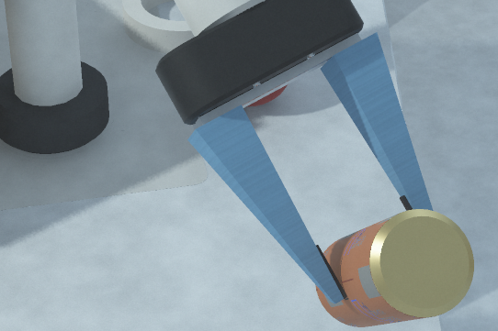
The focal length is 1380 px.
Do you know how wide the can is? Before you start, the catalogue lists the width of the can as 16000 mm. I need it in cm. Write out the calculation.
16000 mm can't be right, so I'll go by the picture.
Depth ≈ 68.2 cm
Opposite edges: (386, 219), (402, 321)
Size in pixels = sqrt((402 - 386)^2 + (321 - 219)^2) = 103 px
Real size = depth * size in pixels / focal length = 68.2 * 103 / 1380 = 5.1 cm
